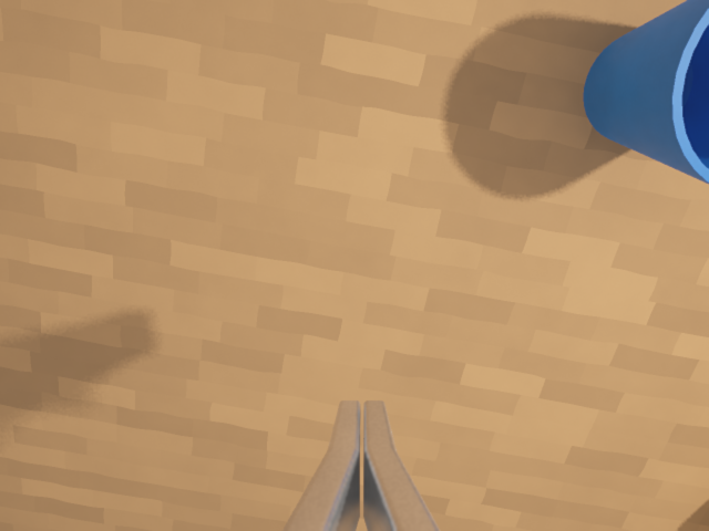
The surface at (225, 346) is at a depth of 30.5 centimeters.
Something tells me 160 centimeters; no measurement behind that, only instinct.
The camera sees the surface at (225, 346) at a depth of 30.5 centimeters.
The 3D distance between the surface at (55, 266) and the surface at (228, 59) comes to 16.9 centimeters.
